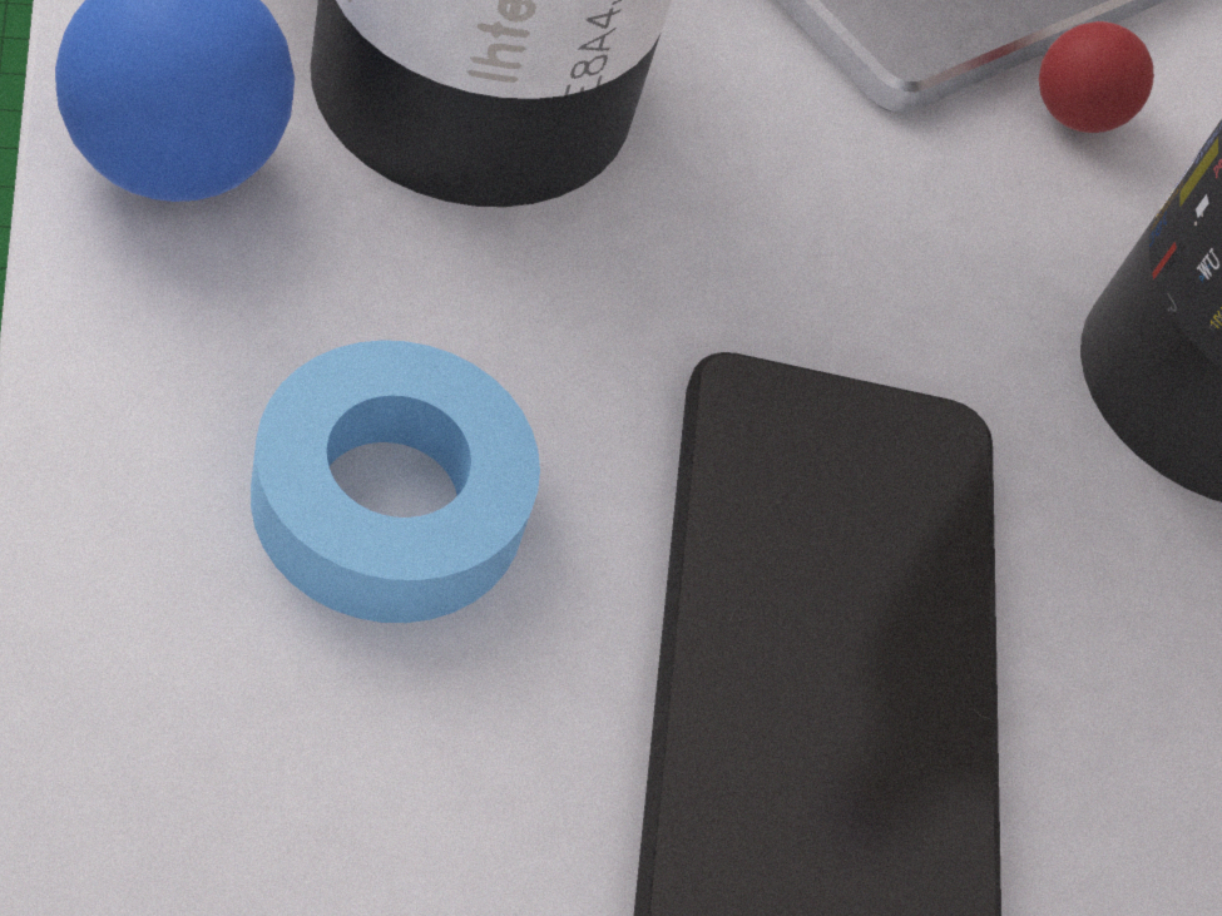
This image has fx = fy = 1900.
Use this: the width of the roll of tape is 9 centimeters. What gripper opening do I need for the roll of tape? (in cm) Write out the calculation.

Real size = 9.0 cm (your figure)
No estimate is needed, so the answer is 9.0 cm.
